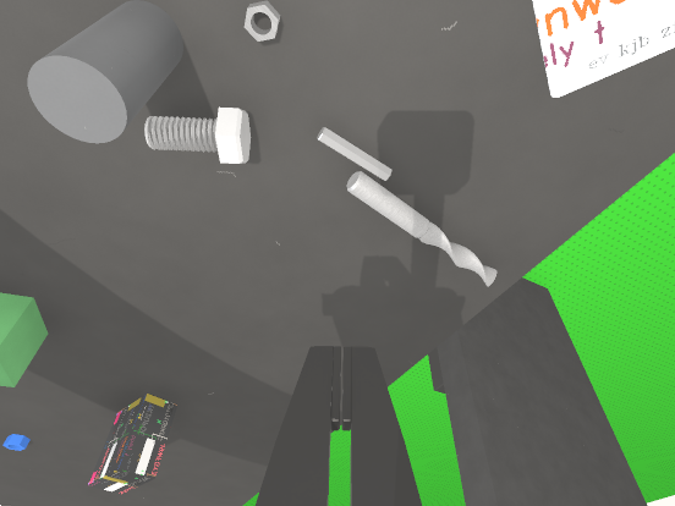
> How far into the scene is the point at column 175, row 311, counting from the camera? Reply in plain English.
That's 31.6 cm.
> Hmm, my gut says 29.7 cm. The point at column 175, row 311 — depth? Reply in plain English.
I'd estimate 31.6 cm.
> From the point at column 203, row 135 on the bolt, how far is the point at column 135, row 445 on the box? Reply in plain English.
Looks like 31 cm.
